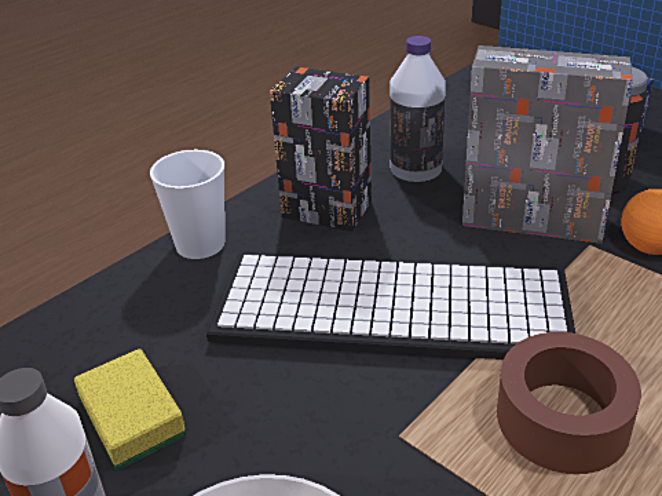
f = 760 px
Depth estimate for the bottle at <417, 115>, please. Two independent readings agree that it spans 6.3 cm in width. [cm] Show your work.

True span ≈ 6.3 cm (as stated)
Endpoints: (391, 108), (443, 108)
Span in the image = 443 - 391 = 52 px
Depth = focal length * true span / span in the image = 760 * 6.3 / 52 = 92.1 cm
